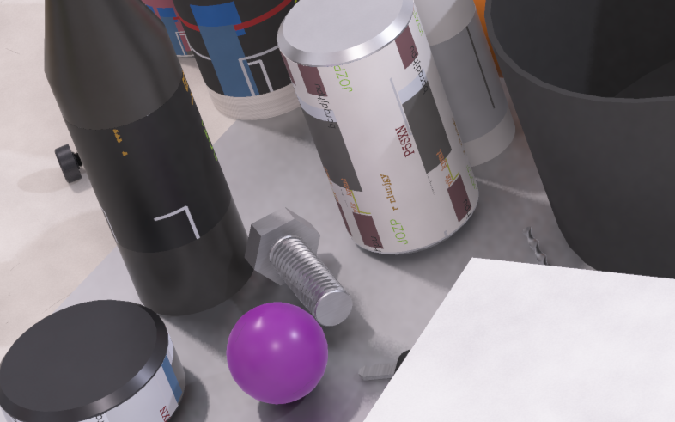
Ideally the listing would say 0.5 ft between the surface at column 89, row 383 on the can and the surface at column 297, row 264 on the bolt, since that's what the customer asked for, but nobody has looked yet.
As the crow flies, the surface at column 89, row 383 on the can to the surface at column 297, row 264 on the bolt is 0.4 ft.
